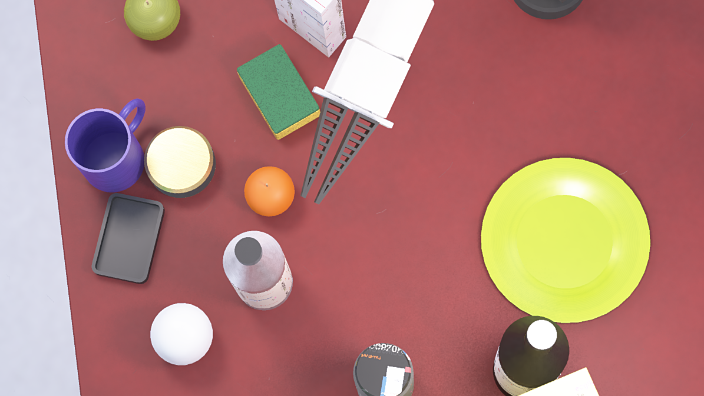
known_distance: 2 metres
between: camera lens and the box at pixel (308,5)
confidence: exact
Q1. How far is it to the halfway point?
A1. 1 metre

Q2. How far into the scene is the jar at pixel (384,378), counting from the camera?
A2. 1.92 metres

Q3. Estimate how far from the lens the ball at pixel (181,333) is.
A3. 2.01 metres

